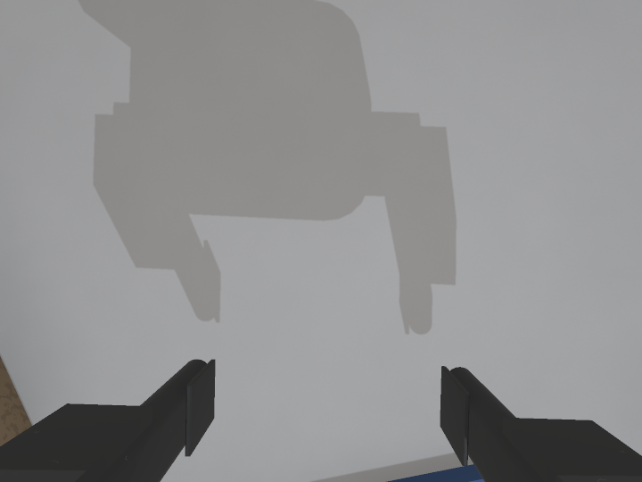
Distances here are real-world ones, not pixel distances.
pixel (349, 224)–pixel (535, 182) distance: 7.4 cm
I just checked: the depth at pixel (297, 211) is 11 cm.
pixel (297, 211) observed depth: 11 cm
